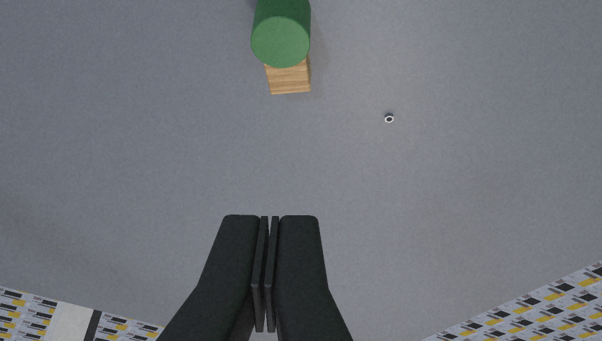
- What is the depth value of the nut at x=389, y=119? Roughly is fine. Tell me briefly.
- The depth of the nut at x=389, y=119 is 52 centimeters.
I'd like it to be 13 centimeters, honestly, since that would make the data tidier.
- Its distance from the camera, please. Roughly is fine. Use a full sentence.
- The z-distance from the camera to the nut at x=389, y=119 is 52 centimeters.
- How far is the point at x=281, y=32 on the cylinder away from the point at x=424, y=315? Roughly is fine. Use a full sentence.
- Going straight from the point at x=281, y=32 on the cylinder to the point at x=424, y=315 covers 70 centimeters.
